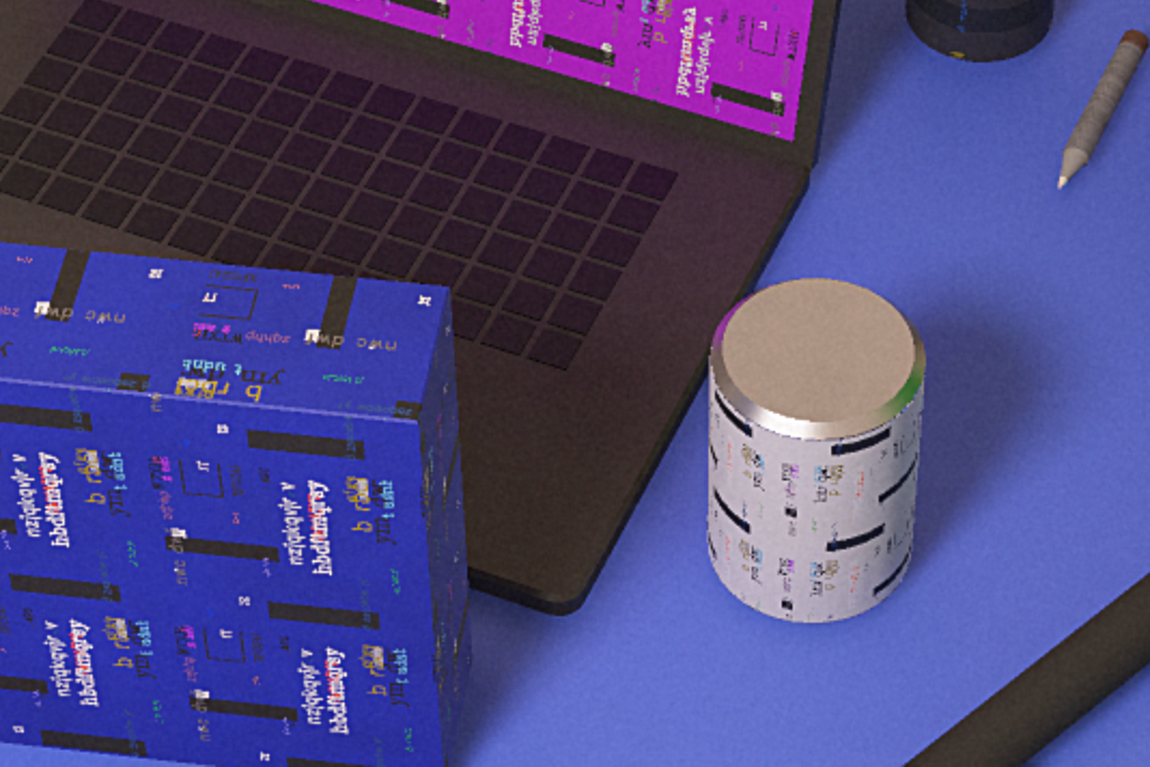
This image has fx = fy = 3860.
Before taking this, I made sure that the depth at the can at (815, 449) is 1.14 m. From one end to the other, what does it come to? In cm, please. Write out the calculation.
Distance from the camera = 114.0 cm, as given
Opposite edges: (806, 623), (821, 279)
Apparent size = √((821 − 806)² + (623 − 279)²) = 344 px
True size = distance from the camera × apparent size ÷ focal length = 114.0 × 344 ÷ 3860 = 10.2 cm
